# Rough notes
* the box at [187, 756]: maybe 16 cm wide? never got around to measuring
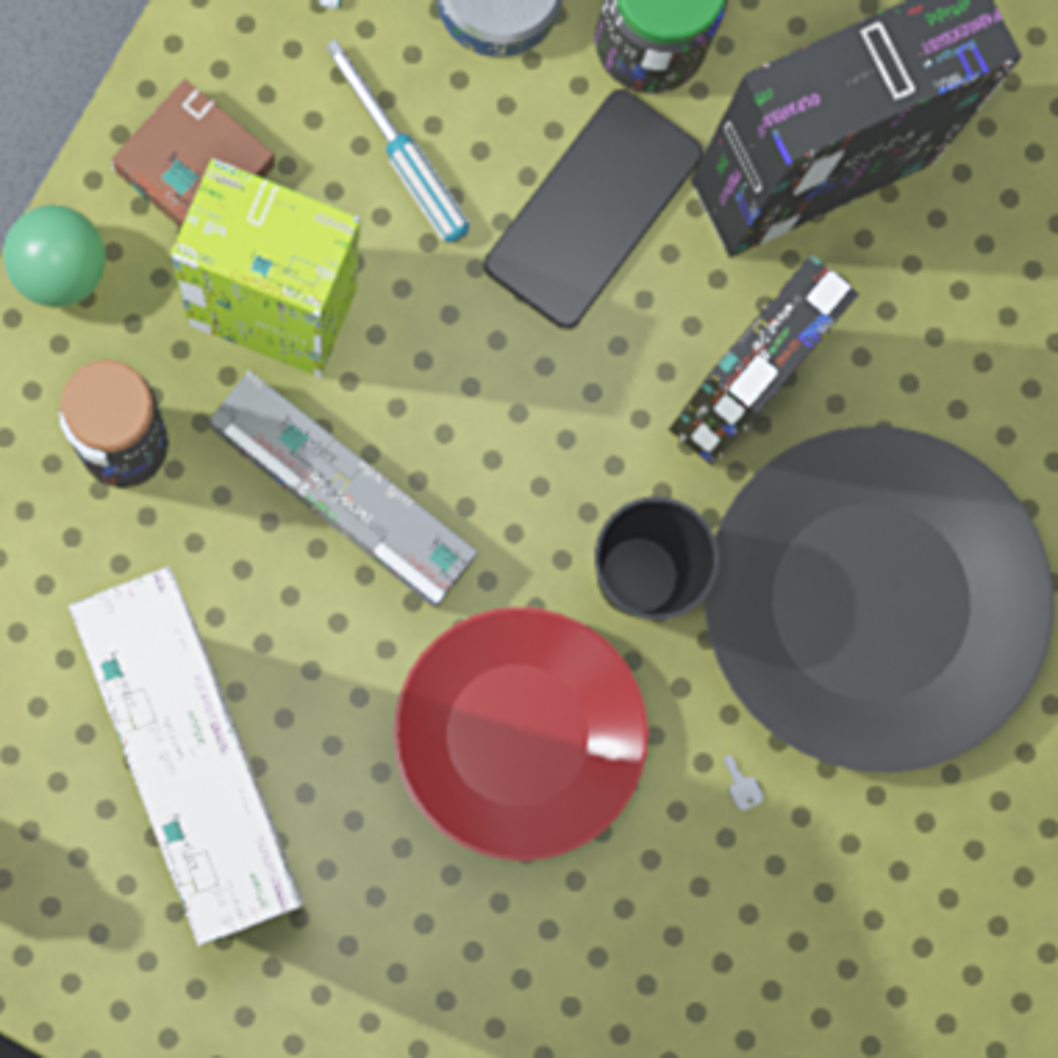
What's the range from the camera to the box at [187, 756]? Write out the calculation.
Actual span ≈ 5.6 cm
Opposite edges: (136, 774), (237, 735)
Span in the image = √((237 − 136)² + (774 − 735)²) = 108 px
Focal length ≈ 2260 px
Depth = focal length × actual span ÷ span in the image = 2260 × 5.6 ÷ 108 = 117.2 cm
